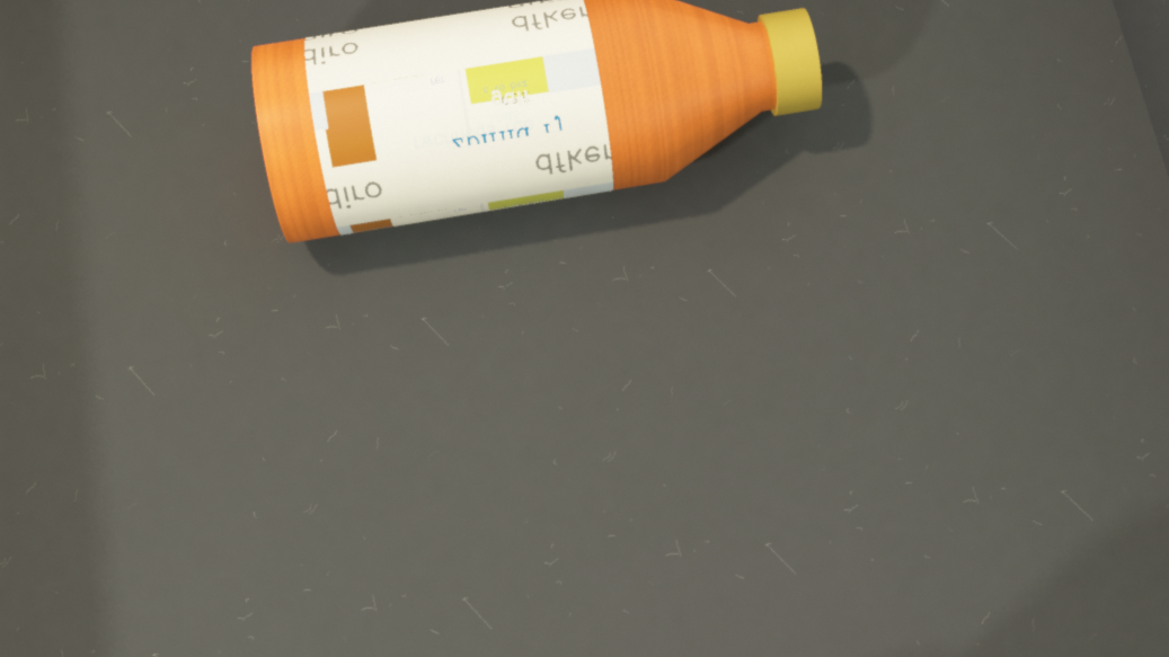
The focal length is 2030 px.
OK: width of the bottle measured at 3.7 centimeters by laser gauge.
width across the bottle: 3.7 centimeters
